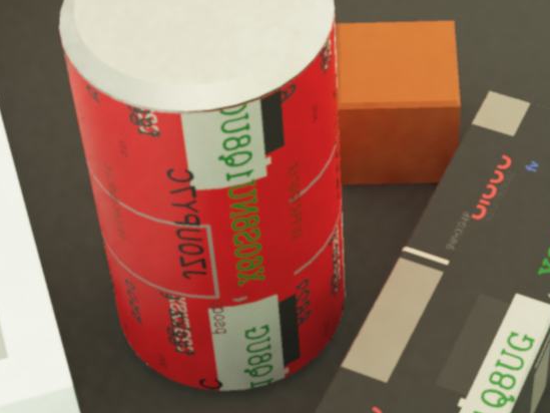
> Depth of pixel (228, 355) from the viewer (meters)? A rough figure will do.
0.45 m
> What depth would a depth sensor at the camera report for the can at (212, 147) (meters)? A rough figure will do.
0.39 m
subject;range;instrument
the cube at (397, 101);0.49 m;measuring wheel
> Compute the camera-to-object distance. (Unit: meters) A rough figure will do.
0.49 m
